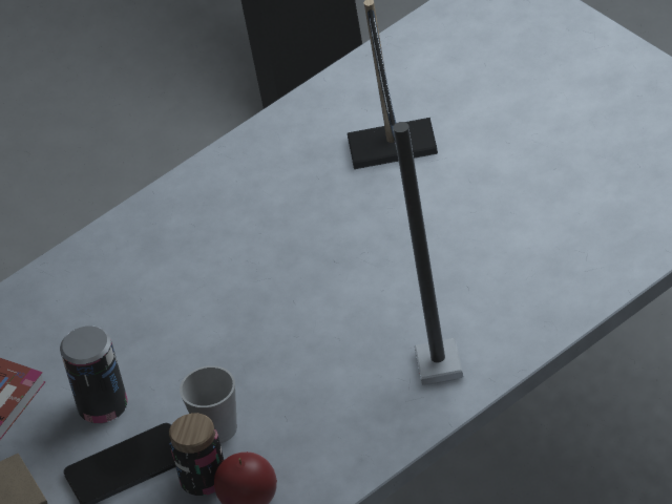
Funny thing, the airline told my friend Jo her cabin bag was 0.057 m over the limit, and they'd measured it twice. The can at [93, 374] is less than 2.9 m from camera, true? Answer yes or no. No
